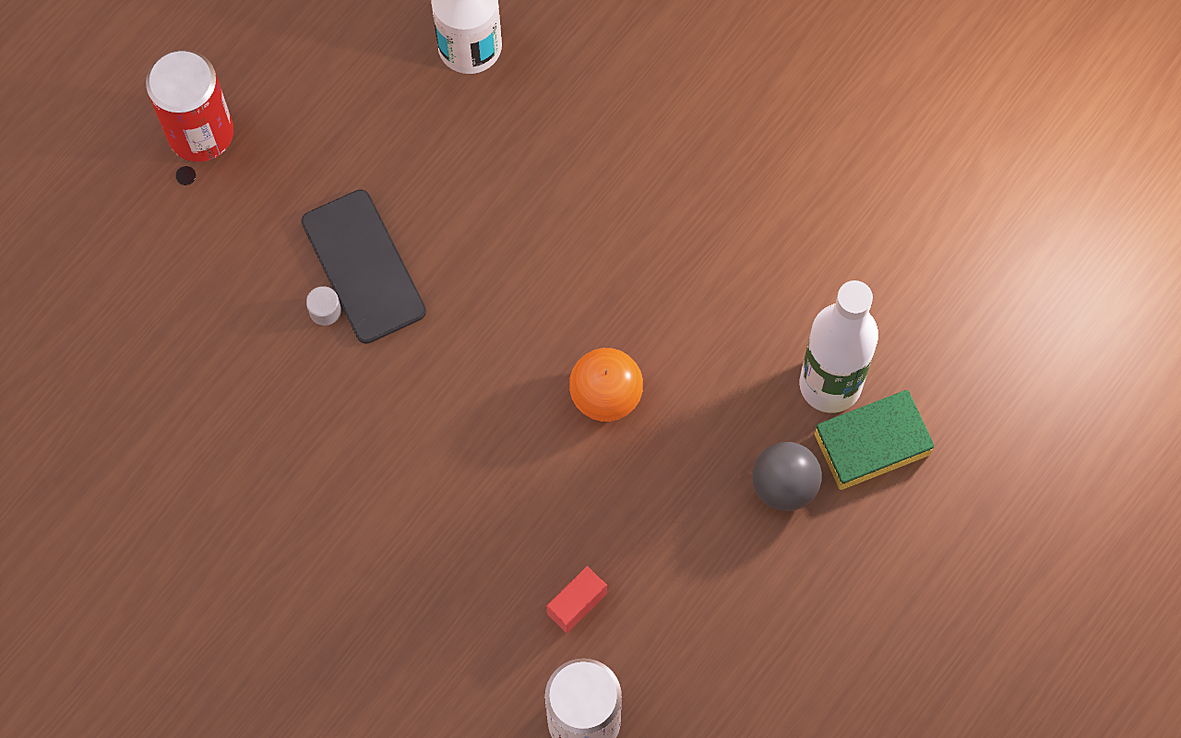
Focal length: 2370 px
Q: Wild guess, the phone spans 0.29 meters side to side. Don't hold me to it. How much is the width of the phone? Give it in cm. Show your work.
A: Distance from the camera ≈ 229.3 cm
Edges: (330, 282), (396, 250)
Size in the image = √((396 - 330)² + (282 - 250)²) = 73 px
Physical size = distance from the camera · size in the image / focal length = 229.3 · 73 / 2370 = 7.1 cm
